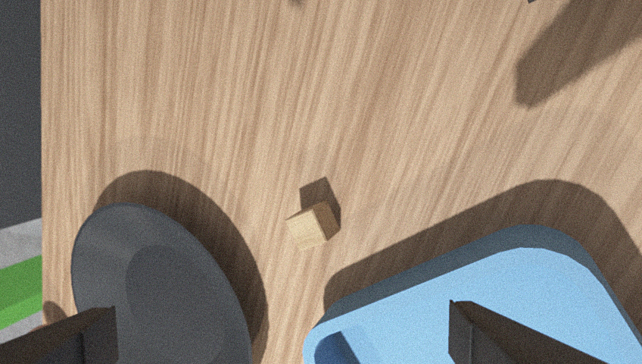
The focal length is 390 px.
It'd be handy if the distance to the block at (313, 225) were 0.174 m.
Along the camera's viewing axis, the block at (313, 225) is 0.221 m out.
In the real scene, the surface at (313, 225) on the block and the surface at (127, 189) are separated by 0.177 m, point to point.
